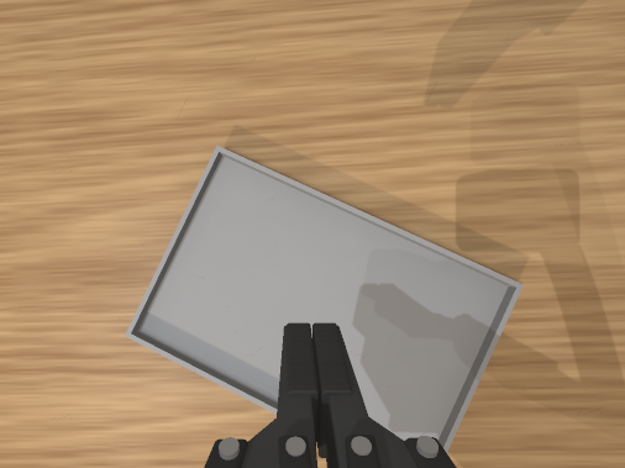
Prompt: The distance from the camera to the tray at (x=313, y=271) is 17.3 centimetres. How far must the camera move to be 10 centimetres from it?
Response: 7.3 centimetres

